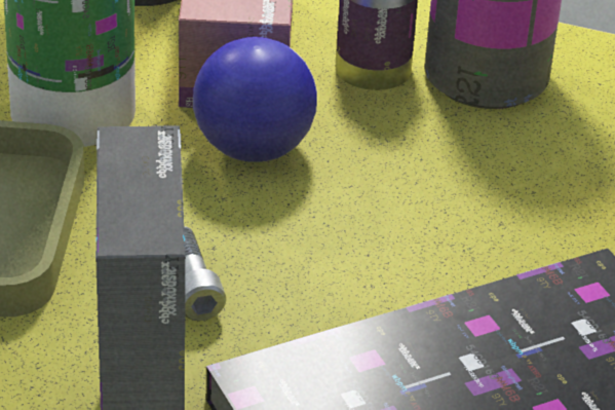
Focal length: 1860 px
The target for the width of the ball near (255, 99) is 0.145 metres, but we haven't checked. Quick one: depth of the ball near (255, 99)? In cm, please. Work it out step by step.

Physical span ≈ 7.1 cm
Edges: (193, 99), (316, 99)
Span in the image = 316 - 193 = 123 px
Depth = focal length · physical span / span in the image = 1860 · 7.1 / 123 = 107.4 cm
